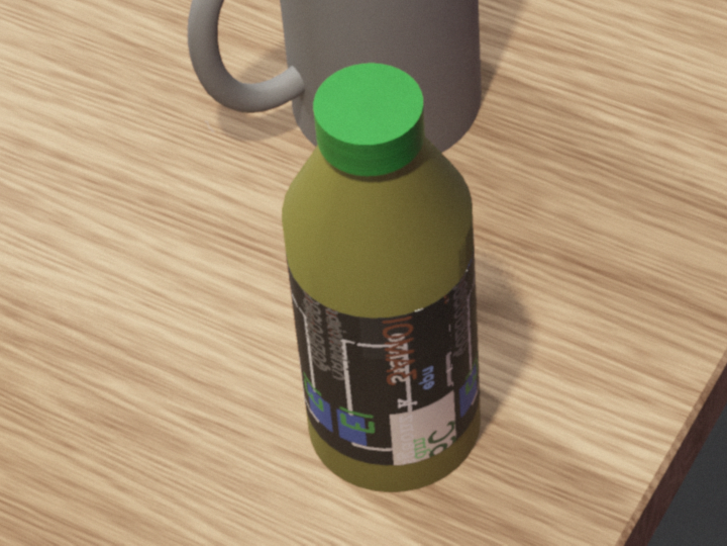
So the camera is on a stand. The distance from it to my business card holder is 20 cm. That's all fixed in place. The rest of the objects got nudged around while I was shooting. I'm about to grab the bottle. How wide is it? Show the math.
Distance from the camera ≈ 73.9 cm
Edges: (289, 282), (474, 273)
Apparent size = √((474 - 289)² + (282 - 273)²) = 185 px
Focal length ≈ 2570 px
True size = distance from the camera · apparent size / focal length = 73.9 · 185 / 2570 = 5.3 cm
